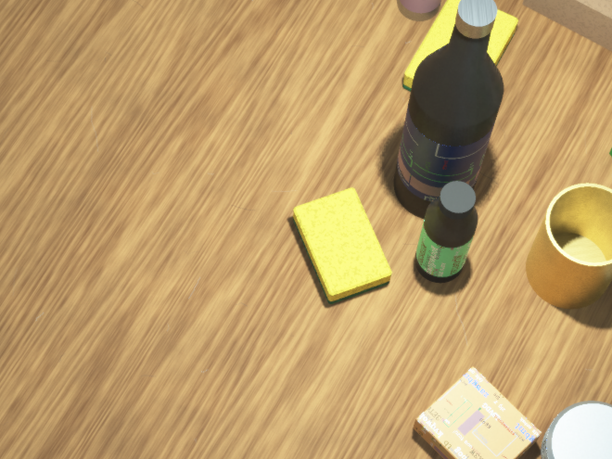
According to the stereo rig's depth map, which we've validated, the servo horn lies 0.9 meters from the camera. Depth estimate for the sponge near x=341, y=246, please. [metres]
Estimated at 1.33 meters.
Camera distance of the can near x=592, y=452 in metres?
1.24 meters, roughly.
